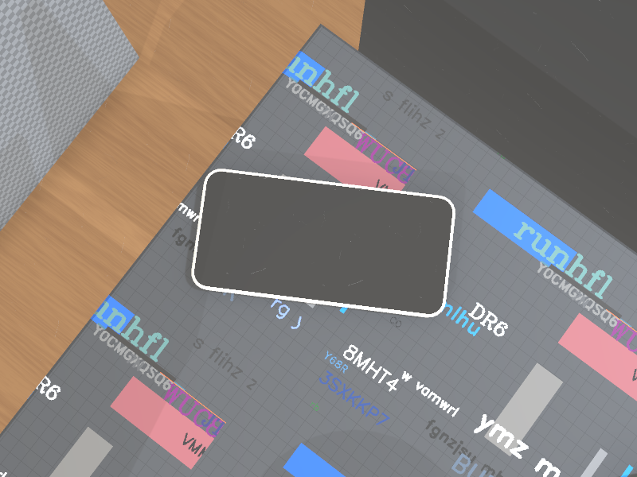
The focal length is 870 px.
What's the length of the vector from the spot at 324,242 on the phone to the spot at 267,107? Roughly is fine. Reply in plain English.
~10 cm
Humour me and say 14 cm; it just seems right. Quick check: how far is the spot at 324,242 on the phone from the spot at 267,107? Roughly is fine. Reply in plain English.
I get 10 cm.
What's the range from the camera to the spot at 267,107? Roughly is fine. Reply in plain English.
56 cm, roughly.
